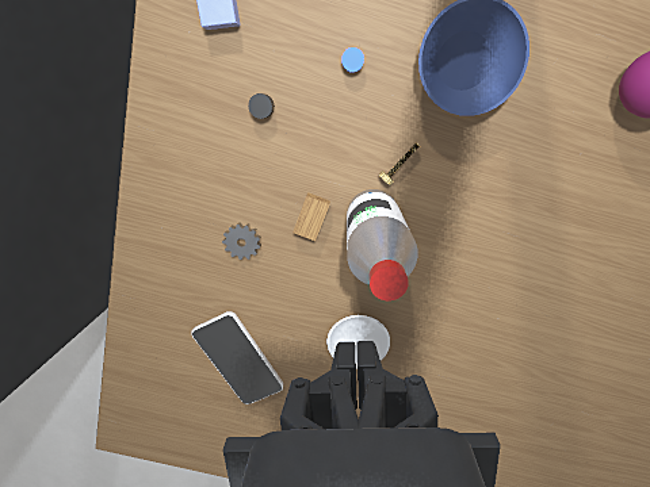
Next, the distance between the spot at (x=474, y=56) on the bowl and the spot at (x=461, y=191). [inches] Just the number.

5.8

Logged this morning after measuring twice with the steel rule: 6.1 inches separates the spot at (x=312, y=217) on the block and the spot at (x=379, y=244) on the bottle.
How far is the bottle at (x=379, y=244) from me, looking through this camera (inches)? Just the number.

12.8

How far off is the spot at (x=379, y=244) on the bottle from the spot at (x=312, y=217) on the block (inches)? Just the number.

6.1

